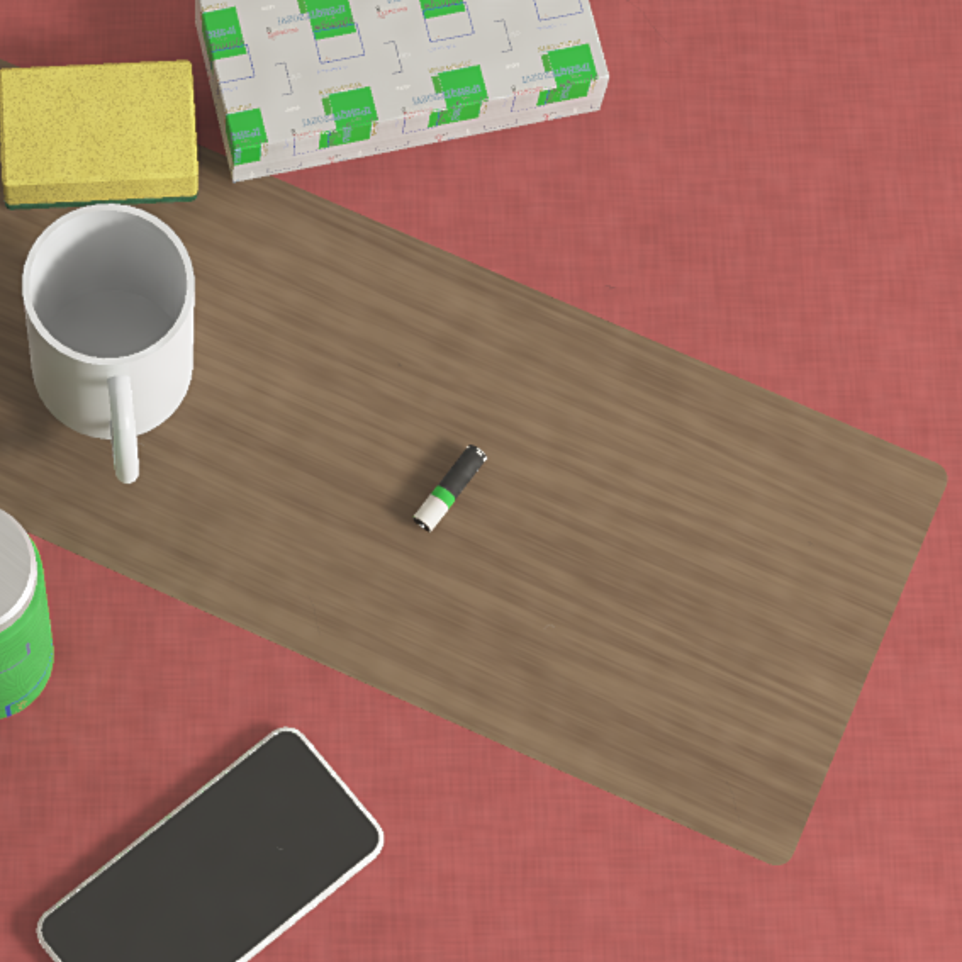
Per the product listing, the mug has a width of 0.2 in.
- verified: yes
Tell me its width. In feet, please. That 0.2 in doesn't fit this picture. I'd estimate 0.2 ft.
